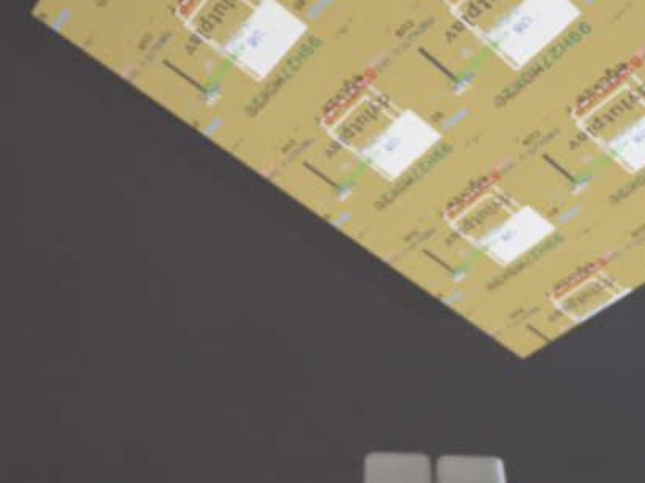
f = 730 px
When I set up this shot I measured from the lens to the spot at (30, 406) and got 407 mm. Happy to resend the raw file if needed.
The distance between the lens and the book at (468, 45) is 227 mm.
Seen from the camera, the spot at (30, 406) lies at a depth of 407 mm.
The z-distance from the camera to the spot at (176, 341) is 364 mm.
